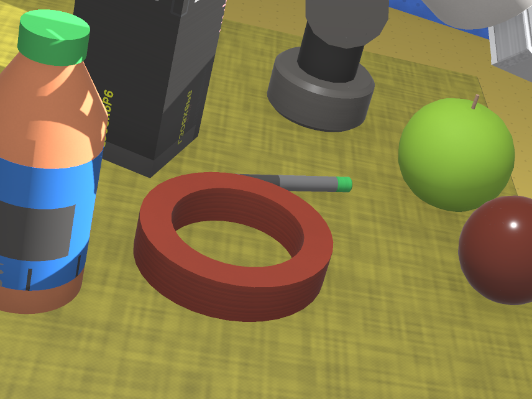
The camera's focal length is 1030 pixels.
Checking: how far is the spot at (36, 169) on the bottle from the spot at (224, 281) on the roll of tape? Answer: 4.6 inches
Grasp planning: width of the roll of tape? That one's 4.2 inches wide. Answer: 4.2 inches
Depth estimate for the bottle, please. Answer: 18.5 inches
